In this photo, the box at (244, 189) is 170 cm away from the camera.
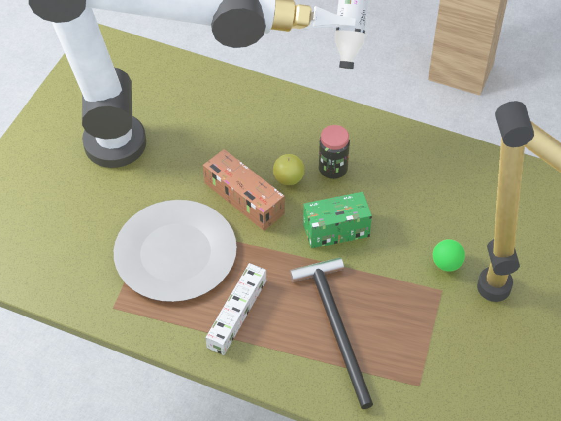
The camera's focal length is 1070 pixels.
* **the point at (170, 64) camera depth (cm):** 193
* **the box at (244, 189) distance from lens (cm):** 170
